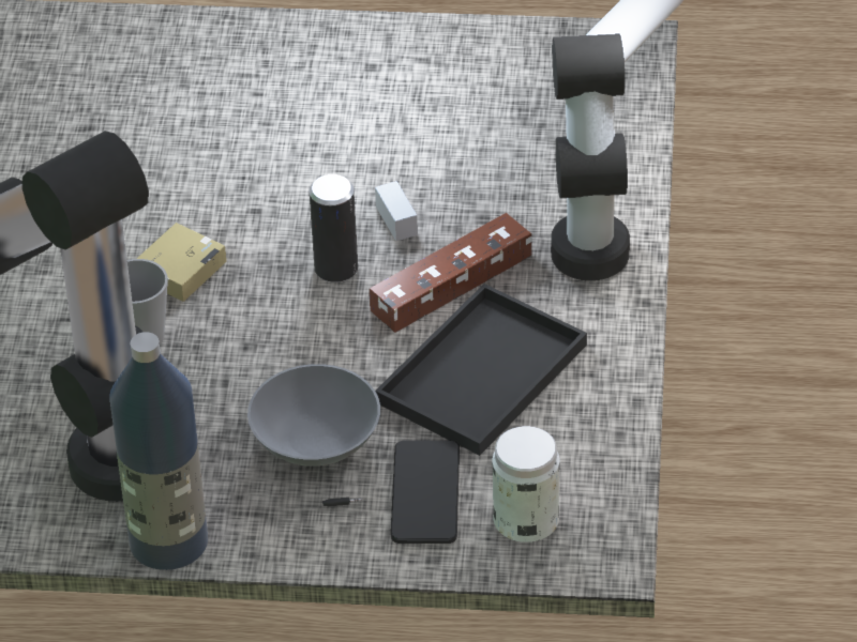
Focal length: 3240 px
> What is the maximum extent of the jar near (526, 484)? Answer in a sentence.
My estimate is 0.4 ft.
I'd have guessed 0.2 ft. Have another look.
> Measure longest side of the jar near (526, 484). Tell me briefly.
About 0.4 ft.
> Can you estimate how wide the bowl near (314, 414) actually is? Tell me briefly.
Somewhere near 0.5 ft.
